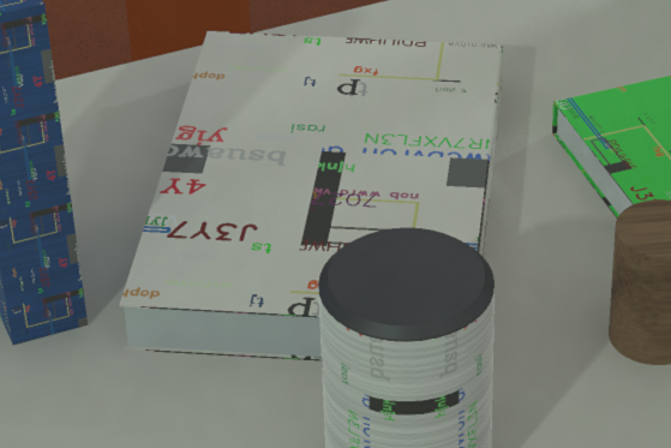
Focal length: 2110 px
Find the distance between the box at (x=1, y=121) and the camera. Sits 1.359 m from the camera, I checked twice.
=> 1.359 m.
